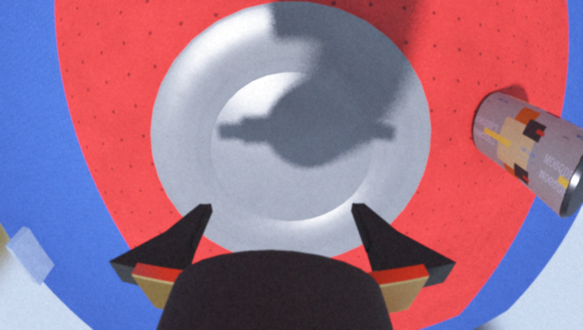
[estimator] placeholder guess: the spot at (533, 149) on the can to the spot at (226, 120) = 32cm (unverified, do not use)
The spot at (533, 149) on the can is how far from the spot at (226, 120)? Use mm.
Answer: A string stretched from the spot at (533, 149) on the can to the spot at (226, 120) would measure 232 millimeters.
